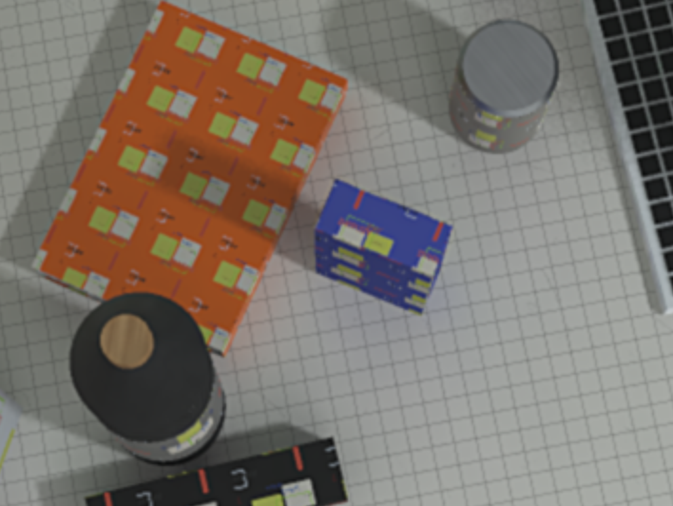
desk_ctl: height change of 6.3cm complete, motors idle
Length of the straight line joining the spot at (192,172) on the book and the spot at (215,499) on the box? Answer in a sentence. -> A straight line from the spot at (192,172) on the book to the spot at (215,499) on the box would be 25cm long.
